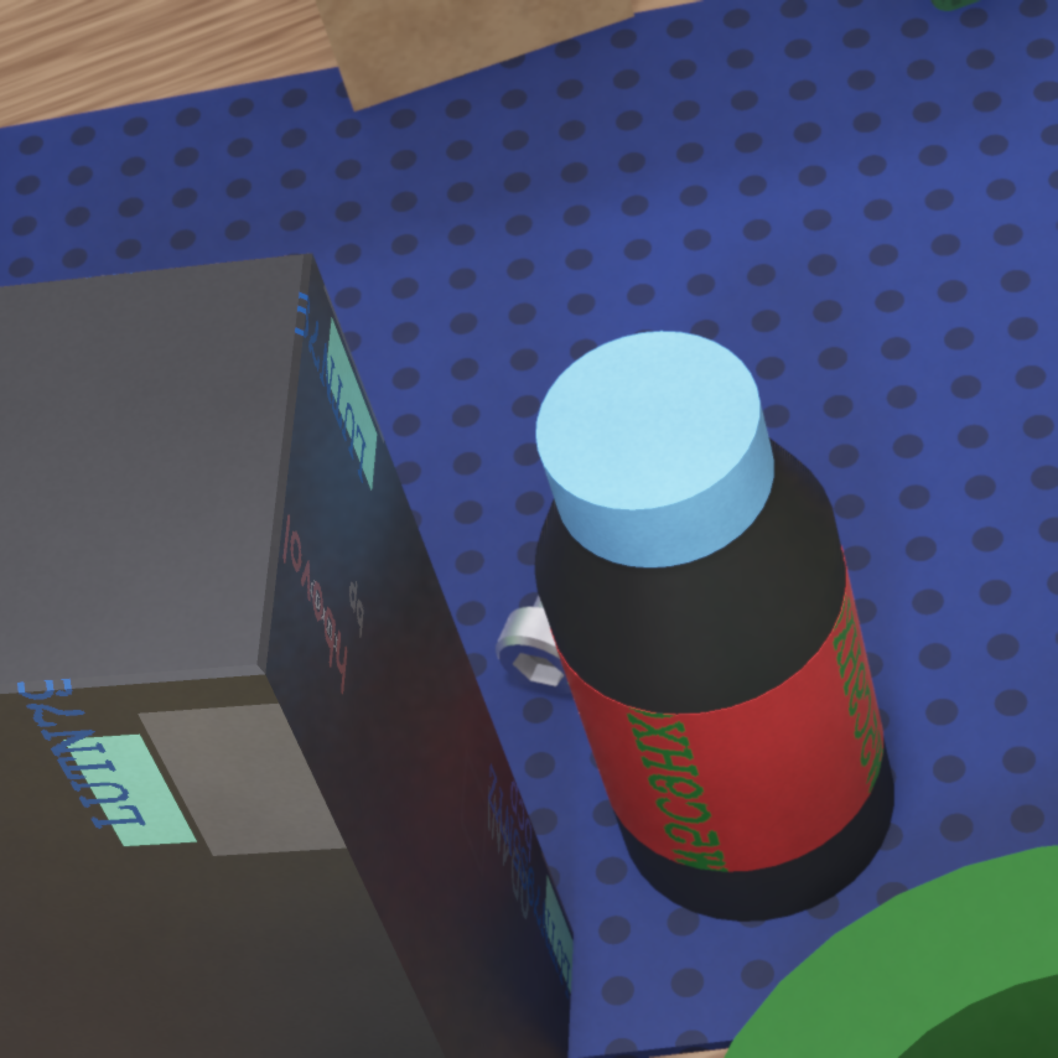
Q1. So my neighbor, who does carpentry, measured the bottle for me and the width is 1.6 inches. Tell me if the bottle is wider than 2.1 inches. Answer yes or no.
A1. No.

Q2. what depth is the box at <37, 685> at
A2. Approximately 14 inches.

